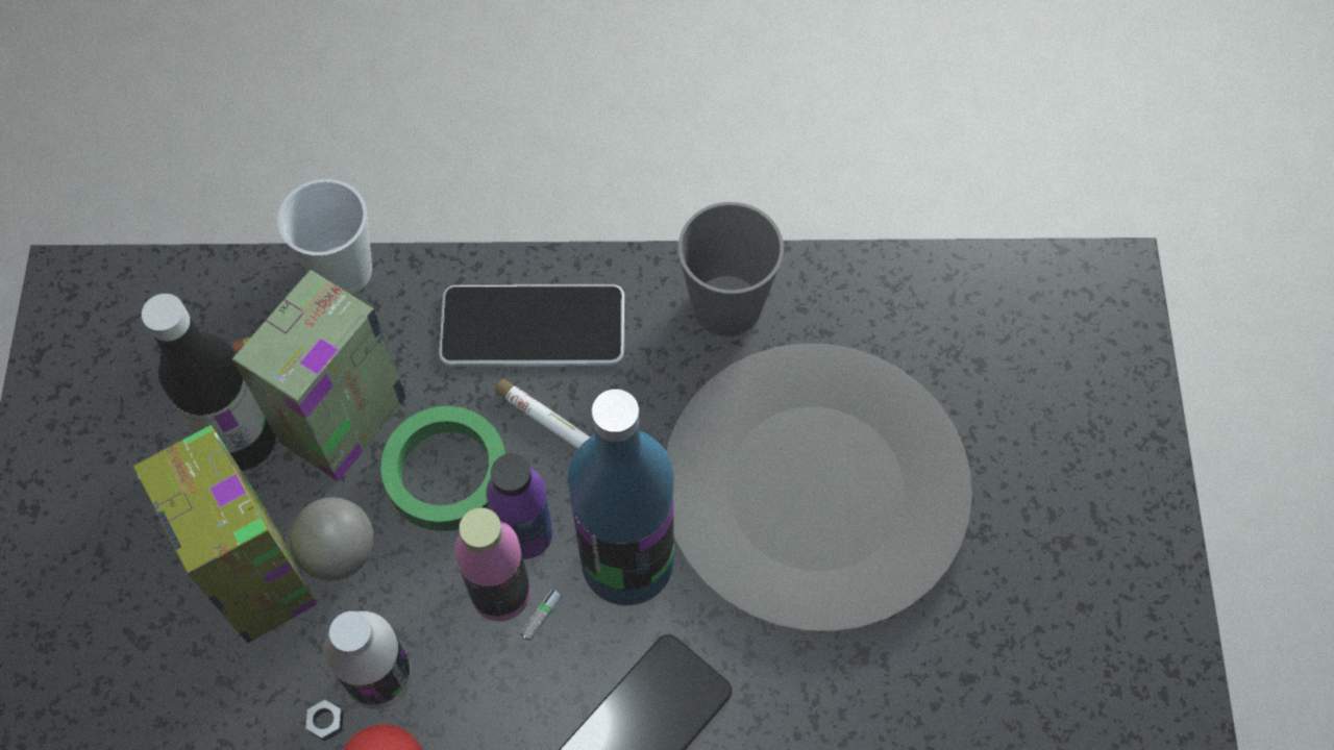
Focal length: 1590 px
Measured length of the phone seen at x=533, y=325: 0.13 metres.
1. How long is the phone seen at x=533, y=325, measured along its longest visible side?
0.13 metres
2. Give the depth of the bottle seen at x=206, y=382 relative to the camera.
roughly 0.98 metres
